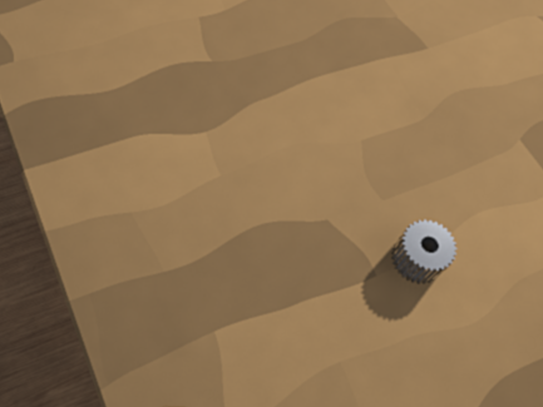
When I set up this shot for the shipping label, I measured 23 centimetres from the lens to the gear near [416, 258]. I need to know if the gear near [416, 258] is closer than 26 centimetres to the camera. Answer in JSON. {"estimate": true}
